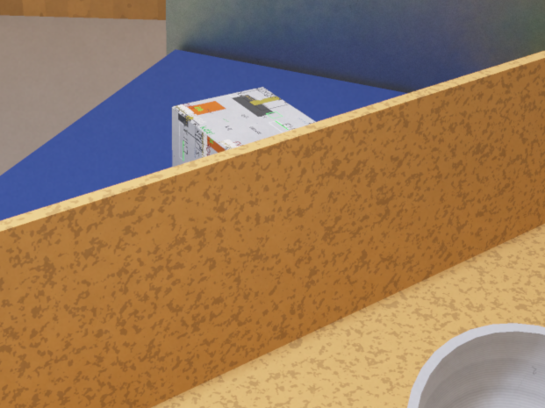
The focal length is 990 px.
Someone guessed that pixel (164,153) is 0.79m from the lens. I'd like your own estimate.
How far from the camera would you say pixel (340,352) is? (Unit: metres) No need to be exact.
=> The depth is 0.5m.
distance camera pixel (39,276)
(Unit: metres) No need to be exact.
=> Depth: 0.39m.
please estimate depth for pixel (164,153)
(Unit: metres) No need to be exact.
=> About 0.69m.
